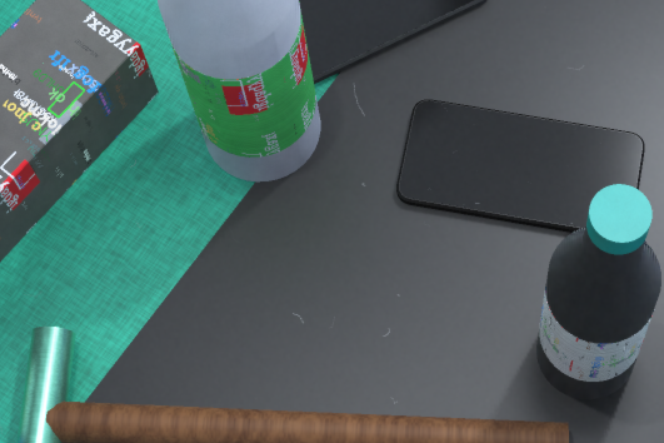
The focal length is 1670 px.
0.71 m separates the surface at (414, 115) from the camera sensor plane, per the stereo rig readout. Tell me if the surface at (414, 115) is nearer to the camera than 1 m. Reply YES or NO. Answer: YES
